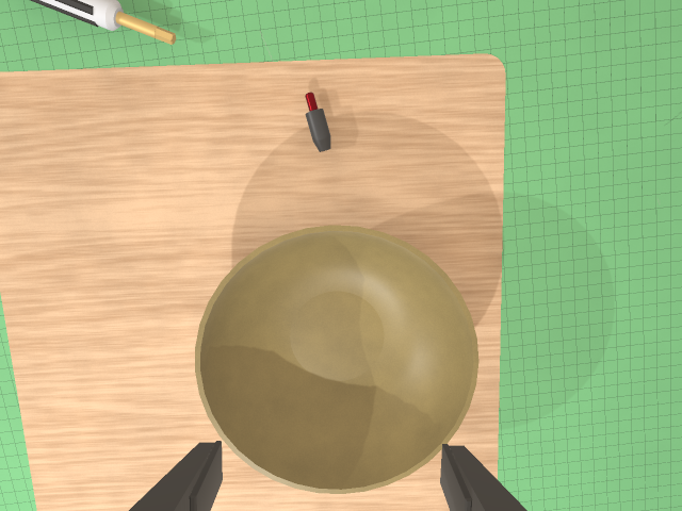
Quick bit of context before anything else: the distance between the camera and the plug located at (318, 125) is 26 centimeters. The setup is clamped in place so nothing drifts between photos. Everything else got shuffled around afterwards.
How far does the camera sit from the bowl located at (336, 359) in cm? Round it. 29
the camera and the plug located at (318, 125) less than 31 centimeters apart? yes
